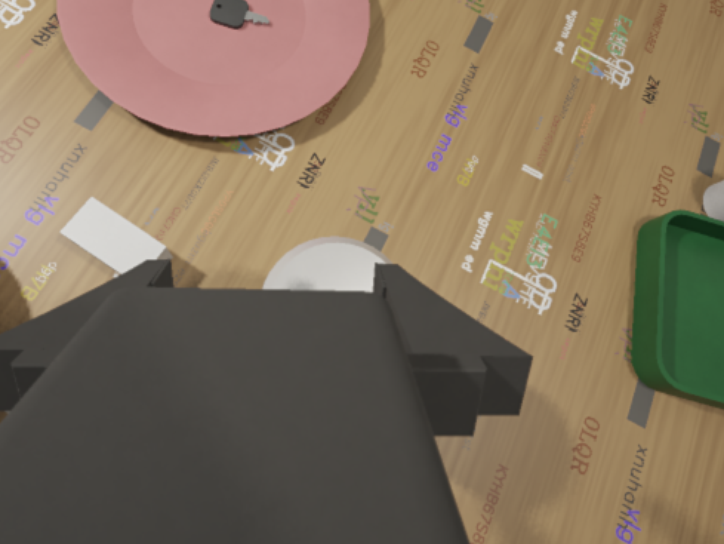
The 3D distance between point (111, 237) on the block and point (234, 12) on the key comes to 20 cm.
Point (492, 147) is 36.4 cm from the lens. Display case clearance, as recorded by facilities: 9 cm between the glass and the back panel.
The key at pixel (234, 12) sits 33.3 cm from the camera.
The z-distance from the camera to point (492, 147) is 36.4 cm.
